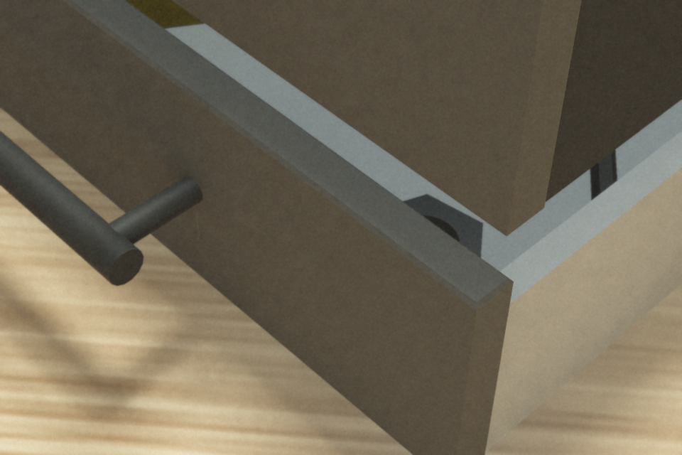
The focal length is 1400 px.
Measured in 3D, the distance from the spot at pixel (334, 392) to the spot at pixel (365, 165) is 7.6 cm.
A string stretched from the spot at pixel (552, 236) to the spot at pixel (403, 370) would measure 4.7 cm.
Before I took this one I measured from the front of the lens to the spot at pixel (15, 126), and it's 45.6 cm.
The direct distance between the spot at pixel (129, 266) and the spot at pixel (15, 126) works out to 12.6 cm.
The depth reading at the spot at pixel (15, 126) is 45.6 cm.
